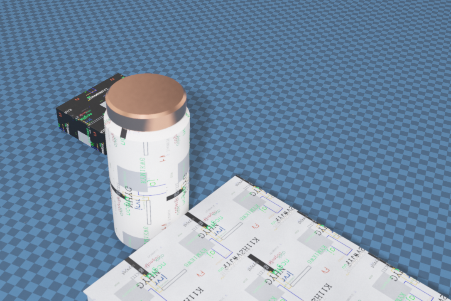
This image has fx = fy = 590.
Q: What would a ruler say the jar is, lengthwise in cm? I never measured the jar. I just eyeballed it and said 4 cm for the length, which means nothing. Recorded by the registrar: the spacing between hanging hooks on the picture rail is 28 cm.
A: 13
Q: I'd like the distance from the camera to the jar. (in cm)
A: 42
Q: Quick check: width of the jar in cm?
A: 6
